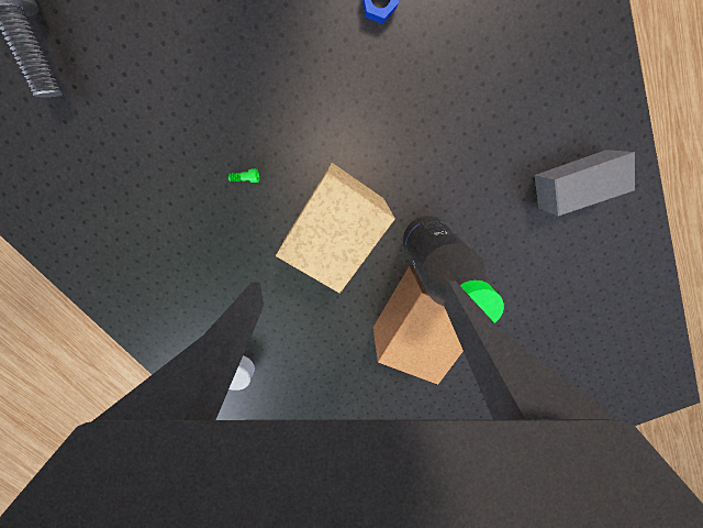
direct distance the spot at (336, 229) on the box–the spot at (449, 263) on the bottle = 3.5 inches.
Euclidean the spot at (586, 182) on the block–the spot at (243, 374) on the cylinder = 16.1 inches.
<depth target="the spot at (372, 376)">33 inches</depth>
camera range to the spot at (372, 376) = 33 inches.
